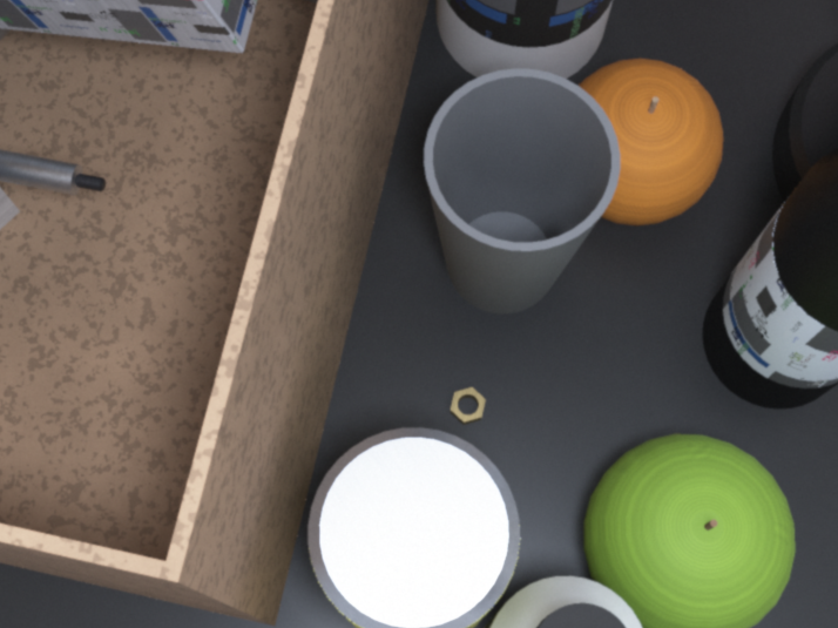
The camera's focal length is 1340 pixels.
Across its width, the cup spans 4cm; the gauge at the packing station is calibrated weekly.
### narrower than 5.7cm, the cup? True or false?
true

